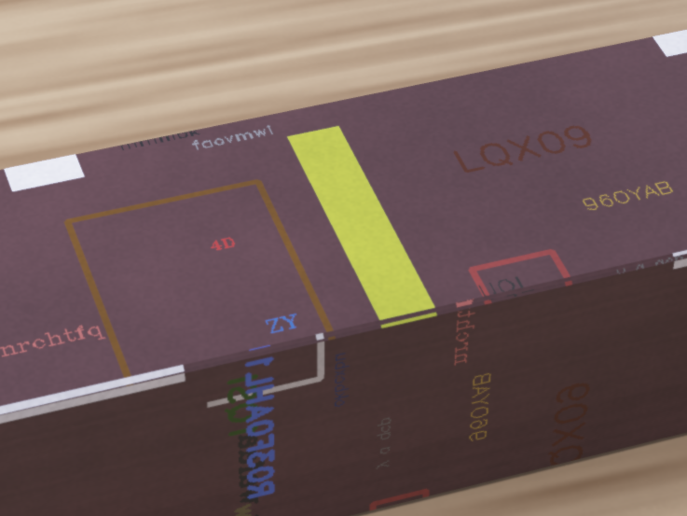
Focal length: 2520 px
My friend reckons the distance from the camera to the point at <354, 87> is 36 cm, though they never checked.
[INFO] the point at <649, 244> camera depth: 35.4 cm
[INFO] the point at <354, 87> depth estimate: 44.1 cm
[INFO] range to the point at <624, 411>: 37.1 cm
